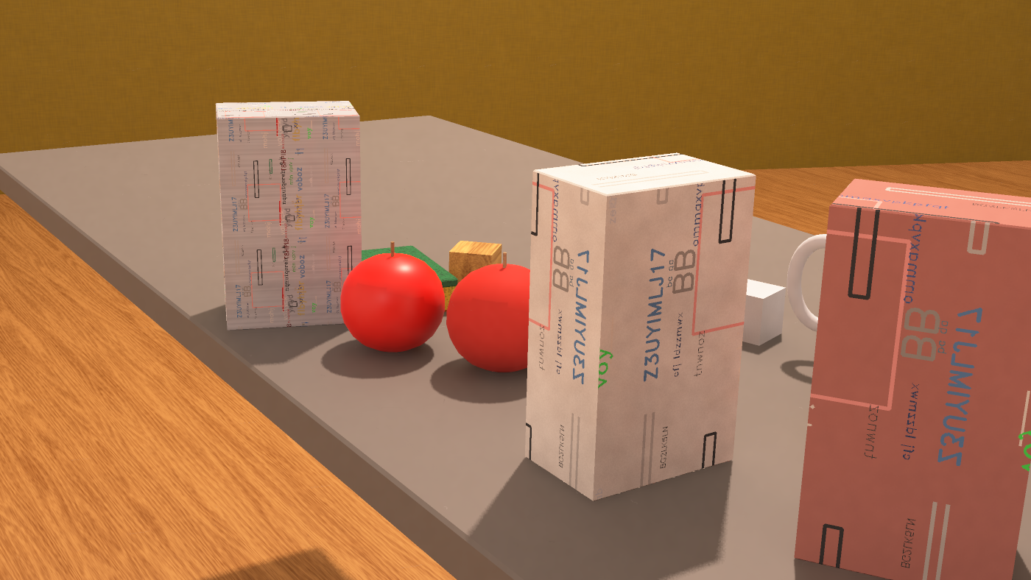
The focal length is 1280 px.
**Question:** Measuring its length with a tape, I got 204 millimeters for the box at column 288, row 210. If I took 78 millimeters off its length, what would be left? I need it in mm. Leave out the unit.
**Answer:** 126

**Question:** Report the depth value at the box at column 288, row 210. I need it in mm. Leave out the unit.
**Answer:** 1138

